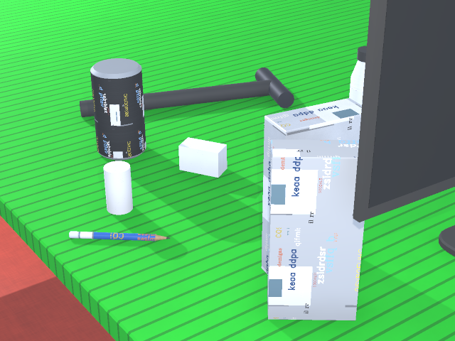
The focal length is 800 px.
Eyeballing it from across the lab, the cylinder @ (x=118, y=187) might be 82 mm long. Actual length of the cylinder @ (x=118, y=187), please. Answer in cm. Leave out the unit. 6.2
